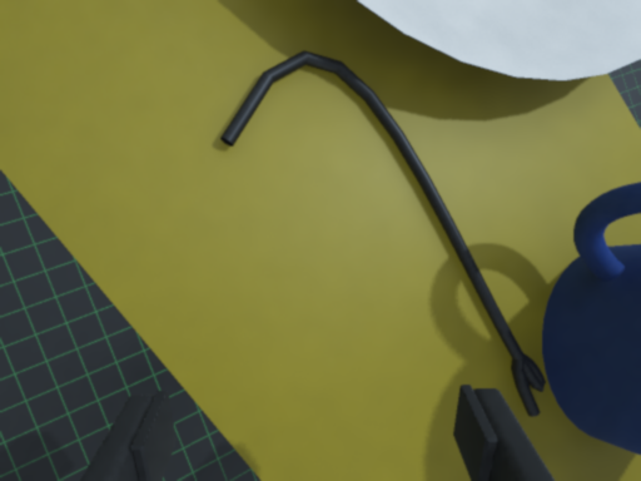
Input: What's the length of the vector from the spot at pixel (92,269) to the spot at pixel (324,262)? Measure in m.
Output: 0.074
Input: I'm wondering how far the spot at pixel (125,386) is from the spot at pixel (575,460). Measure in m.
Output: 0.181
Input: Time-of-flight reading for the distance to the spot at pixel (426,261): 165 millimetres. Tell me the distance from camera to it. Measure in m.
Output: 0.165
